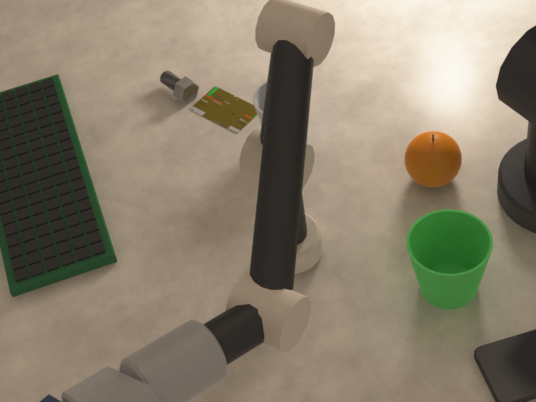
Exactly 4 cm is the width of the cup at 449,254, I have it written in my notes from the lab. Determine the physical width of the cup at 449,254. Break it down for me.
Real span: about 4.0 cm, as given
Answer: 4.0 cm
